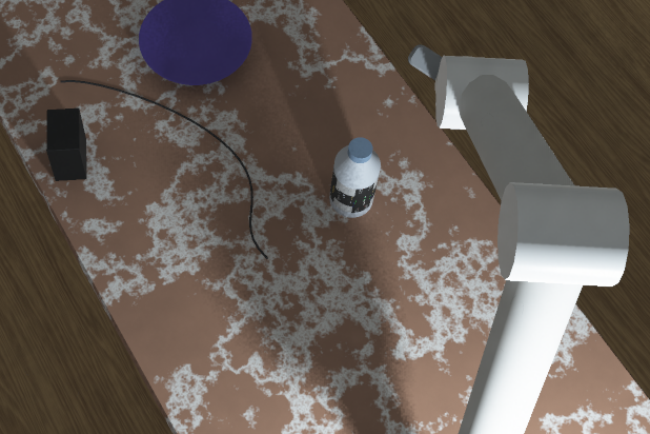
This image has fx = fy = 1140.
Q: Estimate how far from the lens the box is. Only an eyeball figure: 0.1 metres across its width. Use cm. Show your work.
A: Physical size ≈ 5.1 cm
Opposite edges: (46, 144), (85, 144)
Size in the image = 85 − 46 = 39 px
Distance from the camera = focal length × physical size ÷ size in the image = 1140 × 5.1 ÷ 39 = 149.1 cm
